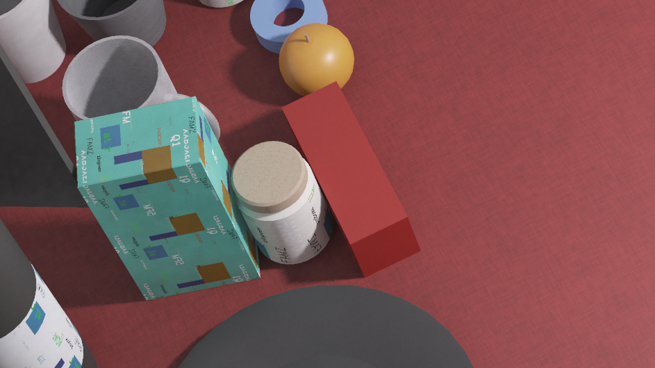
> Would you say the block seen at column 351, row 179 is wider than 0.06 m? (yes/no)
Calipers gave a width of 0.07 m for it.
yes
